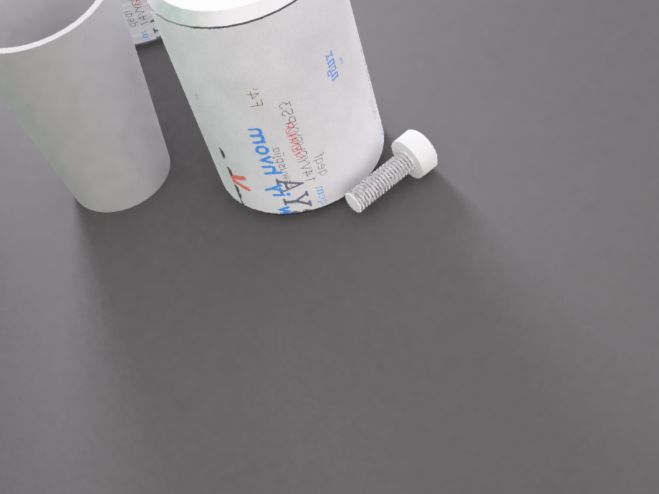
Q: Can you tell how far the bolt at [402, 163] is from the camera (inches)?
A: approximately 19.3 inches
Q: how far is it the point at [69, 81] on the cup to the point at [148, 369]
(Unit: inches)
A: approximately 4.6 inches
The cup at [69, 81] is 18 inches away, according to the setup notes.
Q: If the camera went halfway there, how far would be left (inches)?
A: 9 inches
